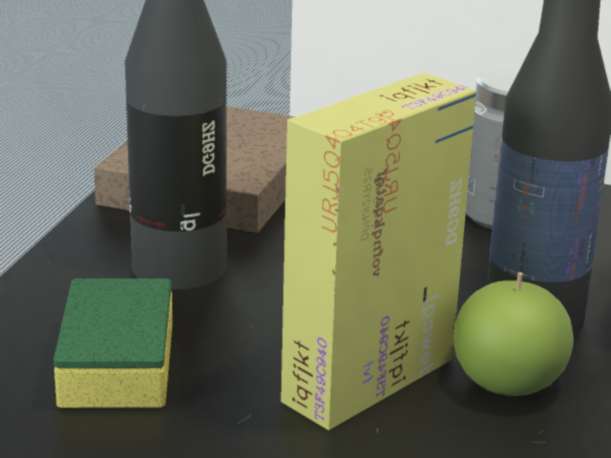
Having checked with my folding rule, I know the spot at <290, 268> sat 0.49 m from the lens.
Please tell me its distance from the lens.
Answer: The answer is 0.49 m.
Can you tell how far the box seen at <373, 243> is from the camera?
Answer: It's 0.483 m away.
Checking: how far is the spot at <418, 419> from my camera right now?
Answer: 0.512 m from the camera.
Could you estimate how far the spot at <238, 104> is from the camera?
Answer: 2.423 m.
